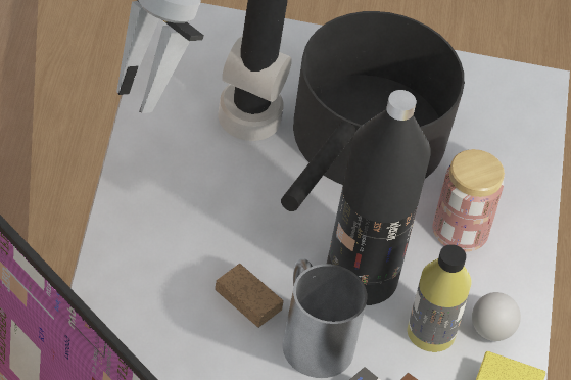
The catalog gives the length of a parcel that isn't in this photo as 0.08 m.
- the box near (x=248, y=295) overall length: 0.08 m
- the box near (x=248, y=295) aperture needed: 0.04 m
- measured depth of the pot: 2.77 m
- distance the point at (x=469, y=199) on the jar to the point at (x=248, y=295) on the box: 0.28 m
